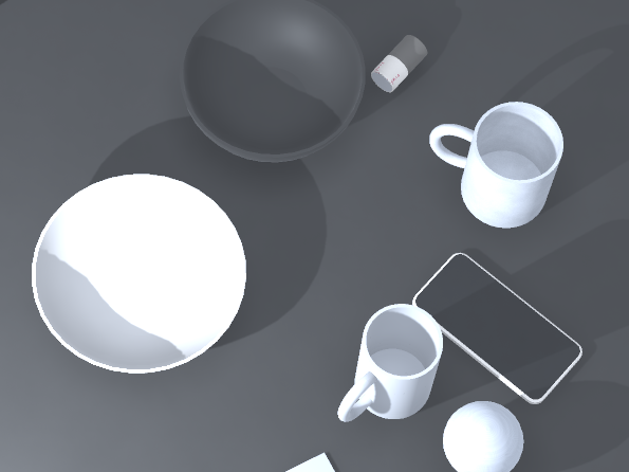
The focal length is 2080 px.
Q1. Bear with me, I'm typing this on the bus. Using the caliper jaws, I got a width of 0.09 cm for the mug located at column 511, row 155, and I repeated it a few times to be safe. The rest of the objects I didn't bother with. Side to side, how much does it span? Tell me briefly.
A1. It looks closer to 0.09 meters, so I'd double-check that 0.09 cm.

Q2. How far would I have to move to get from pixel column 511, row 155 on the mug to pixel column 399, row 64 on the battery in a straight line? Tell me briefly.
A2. The distance is about 0.13 meters.

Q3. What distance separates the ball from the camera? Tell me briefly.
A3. The camera is 1.71 meters from the ball.

